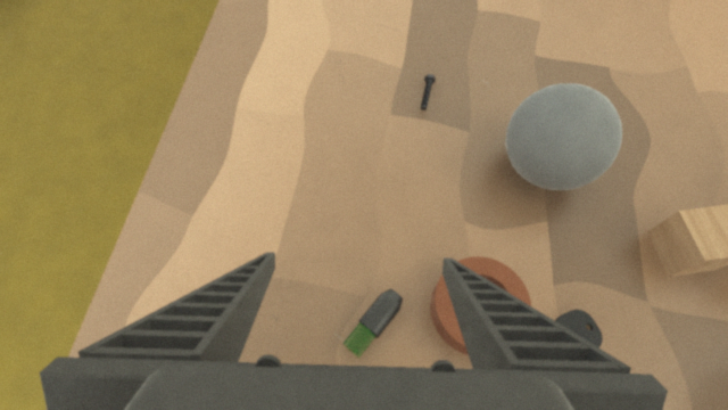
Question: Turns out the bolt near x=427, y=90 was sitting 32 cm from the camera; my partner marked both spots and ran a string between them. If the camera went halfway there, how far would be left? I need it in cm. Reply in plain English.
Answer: That comes to 16 cm.

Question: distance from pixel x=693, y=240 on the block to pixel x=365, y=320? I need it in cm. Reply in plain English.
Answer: Straight-line distance, pixel x=693, y=240 on the block to pixel x=365, y=320: 19.2 cm.

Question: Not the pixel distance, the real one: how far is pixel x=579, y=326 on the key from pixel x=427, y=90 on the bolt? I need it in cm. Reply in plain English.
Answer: Taking depth into account, pixel x=579, y=326 on the key and pixel x=427, y=90 on the bolt are 19 cm apart.

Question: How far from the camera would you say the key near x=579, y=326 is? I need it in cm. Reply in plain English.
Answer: The camera sees the key near x=579, y=326 at a depth of 24.6 cm.

